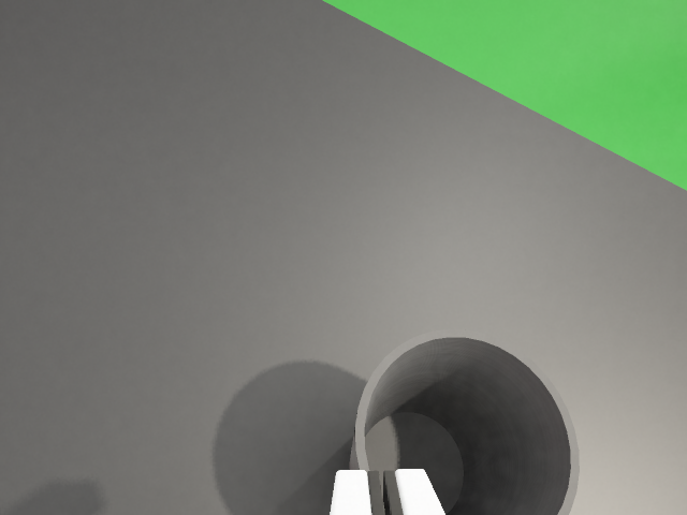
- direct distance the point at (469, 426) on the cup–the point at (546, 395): 5.3 centimeters
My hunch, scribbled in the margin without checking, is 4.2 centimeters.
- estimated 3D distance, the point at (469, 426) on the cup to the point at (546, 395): 5.3 centimeters
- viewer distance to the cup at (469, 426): 25 centimeters
